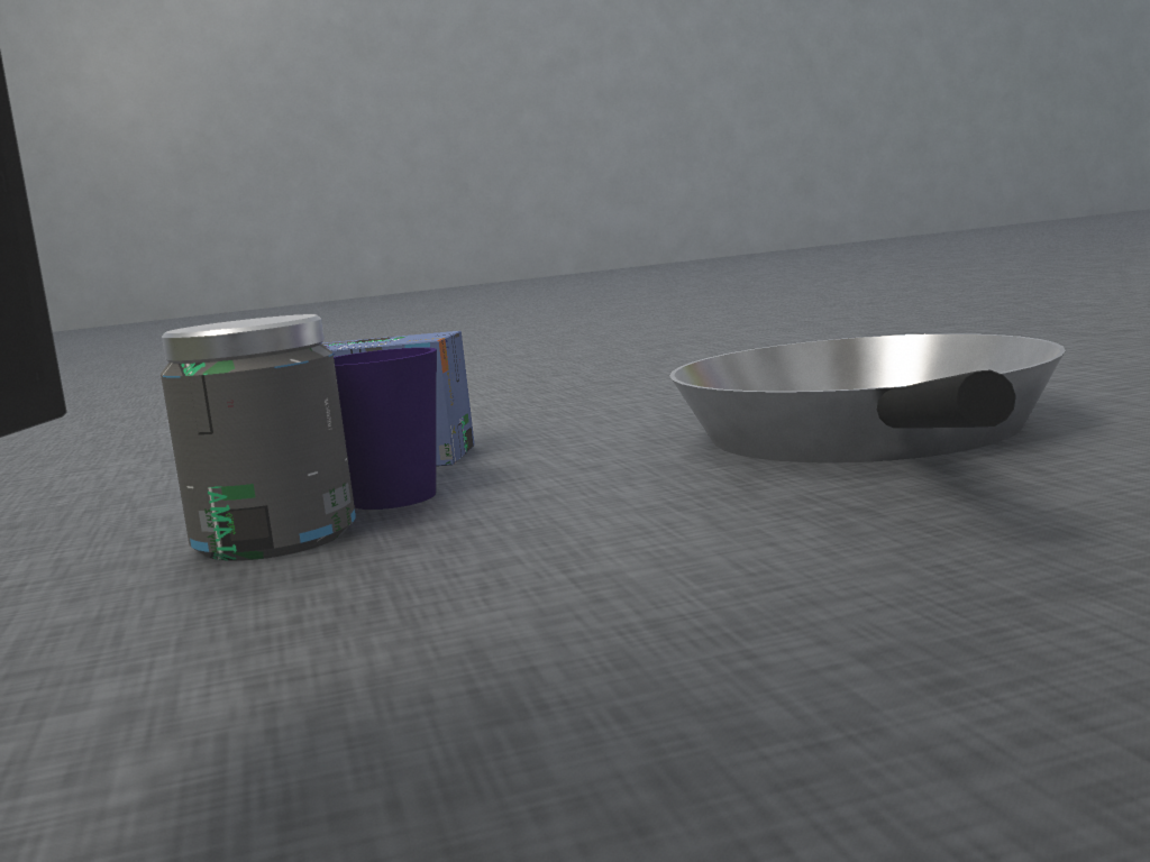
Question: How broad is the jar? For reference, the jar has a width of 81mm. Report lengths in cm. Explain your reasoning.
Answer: Physical size = 8.1 cm (given)
No estimate is needed, so the answer is 8.1 cm.
